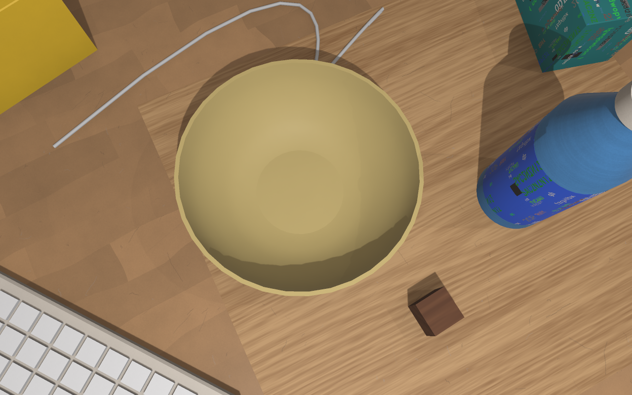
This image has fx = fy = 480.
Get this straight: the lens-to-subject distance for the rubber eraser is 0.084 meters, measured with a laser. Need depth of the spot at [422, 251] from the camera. 0.395 meters
